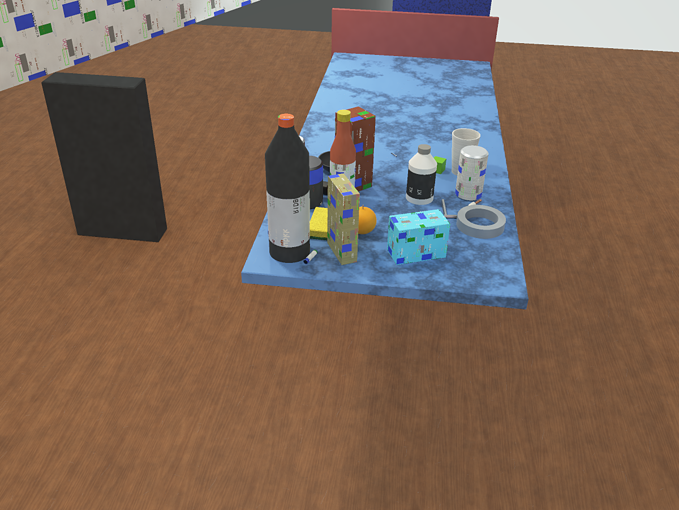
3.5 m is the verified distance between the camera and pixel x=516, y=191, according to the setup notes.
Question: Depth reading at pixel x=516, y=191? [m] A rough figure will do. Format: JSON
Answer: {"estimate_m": 3.5}

